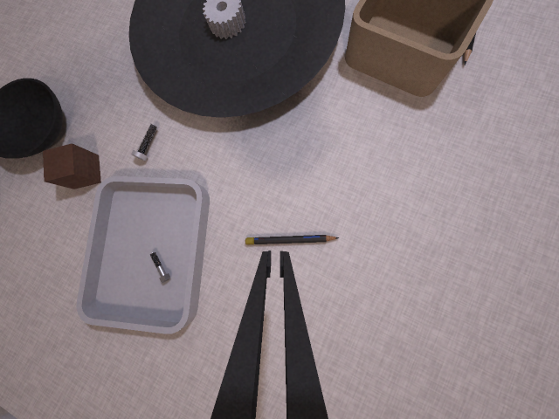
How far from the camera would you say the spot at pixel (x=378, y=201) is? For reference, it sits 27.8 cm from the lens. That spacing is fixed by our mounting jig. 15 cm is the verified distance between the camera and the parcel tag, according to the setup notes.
27.8 cm
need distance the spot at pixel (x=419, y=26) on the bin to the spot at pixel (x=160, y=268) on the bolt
Approx. 41 cm
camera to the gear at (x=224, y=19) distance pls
Approx. 30.4 cm
